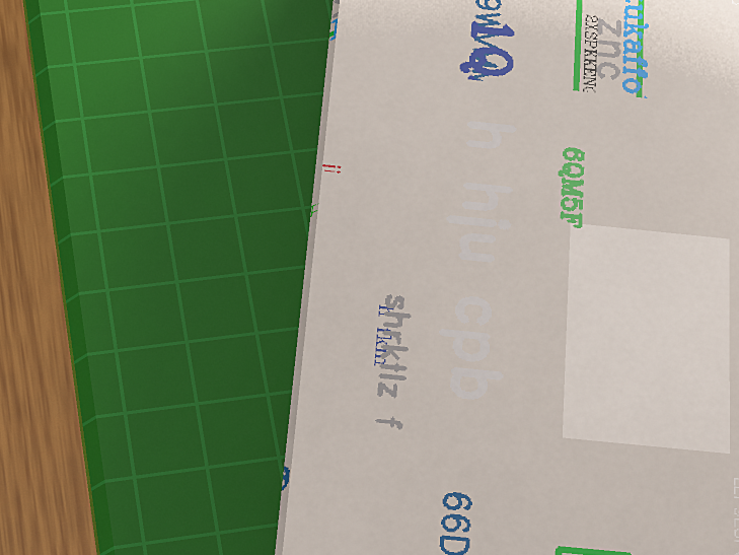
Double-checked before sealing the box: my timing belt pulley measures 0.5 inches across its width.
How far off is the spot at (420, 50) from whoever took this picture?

11.1 inches

